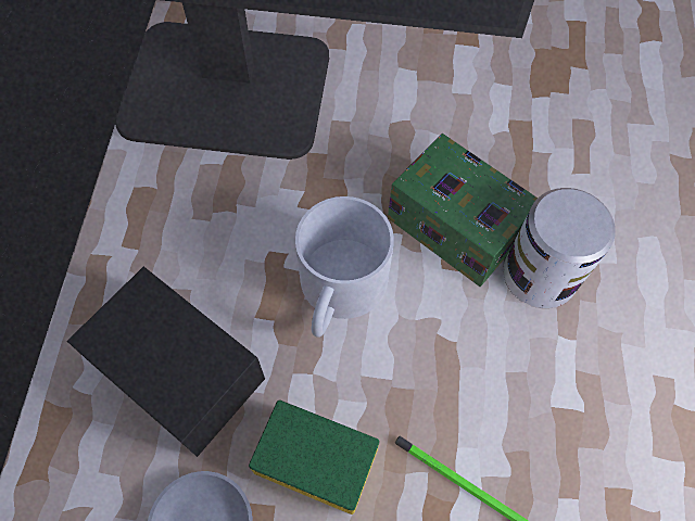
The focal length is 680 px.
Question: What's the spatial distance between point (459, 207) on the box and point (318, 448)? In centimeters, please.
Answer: Around 25.2 cm

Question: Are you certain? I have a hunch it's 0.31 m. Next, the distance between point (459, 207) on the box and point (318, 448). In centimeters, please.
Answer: Around 25.2 cm

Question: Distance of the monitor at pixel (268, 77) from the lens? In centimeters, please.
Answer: Around 77.6 cm

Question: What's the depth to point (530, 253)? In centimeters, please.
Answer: Around 59.8 cm

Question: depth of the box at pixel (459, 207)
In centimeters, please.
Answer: Around 63.7 cm

